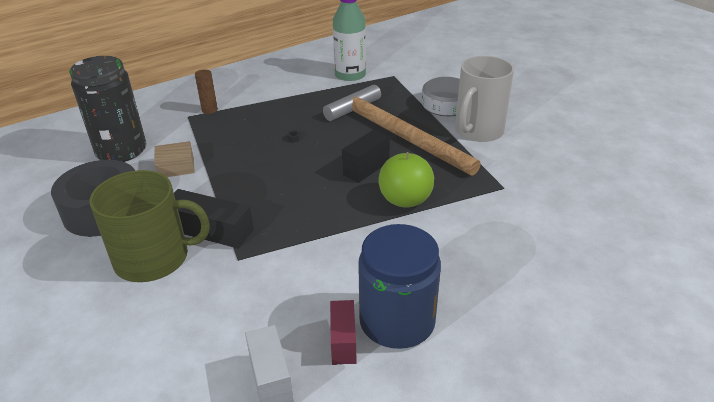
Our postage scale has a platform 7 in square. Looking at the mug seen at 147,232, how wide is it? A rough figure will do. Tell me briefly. About 4 in.
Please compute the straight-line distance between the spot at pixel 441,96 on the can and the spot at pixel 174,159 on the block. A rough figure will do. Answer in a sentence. It comes to 17 in.
